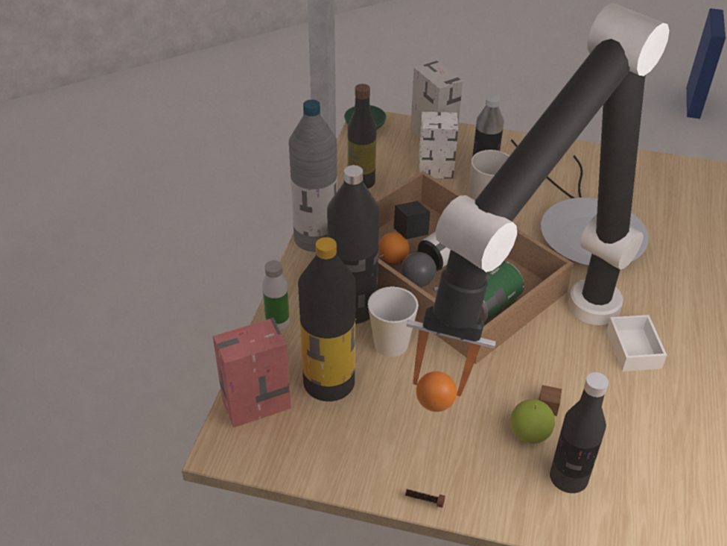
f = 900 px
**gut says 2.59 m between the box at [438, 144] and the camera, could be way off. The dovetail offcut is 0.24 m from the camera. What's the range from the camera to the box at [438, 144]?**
1.88 m.

